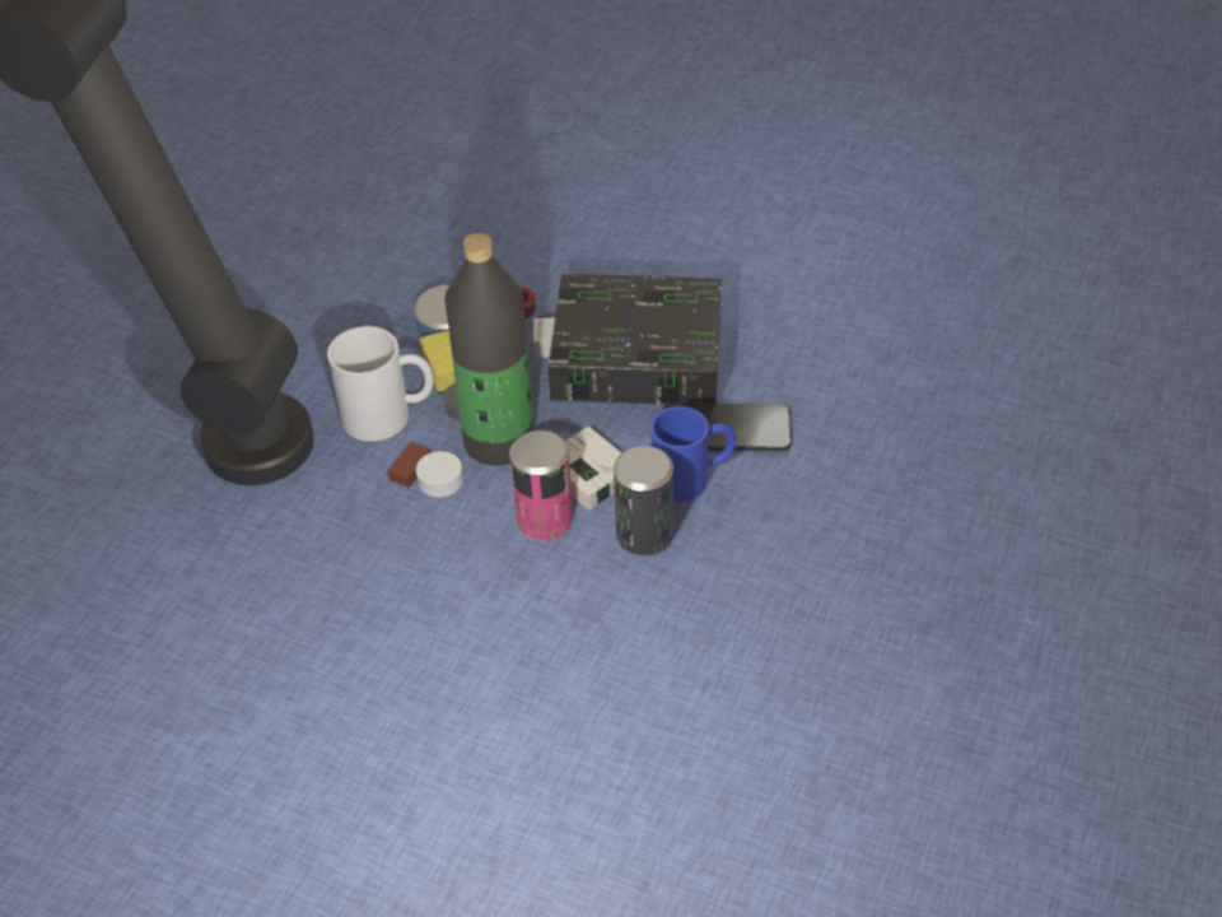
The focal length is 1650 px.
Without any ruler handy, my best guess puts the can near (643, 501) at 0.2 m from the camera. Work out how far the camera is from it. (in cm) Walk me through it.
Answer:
True size: about 6.4 cm
Edges: (615, 501), (672, 501)
Size in pixels = 672 - 615 = 57 px
Distance = focal length * true size / size in pixels = 1650 * 6.4 / 57 = 185.3 cm
